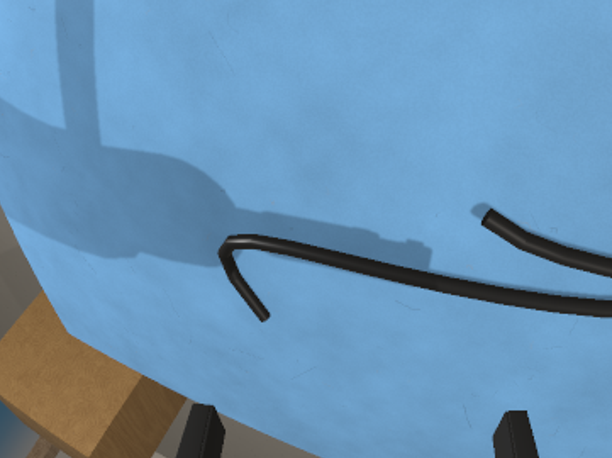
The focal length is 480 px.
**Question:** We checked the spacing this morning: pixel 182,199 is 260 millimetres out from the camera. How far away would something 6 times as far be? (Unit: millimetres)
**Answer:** 1560 millimetres.

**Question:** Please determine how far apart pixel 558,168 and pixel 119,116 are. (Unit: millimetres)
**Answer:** 210 millimetres.

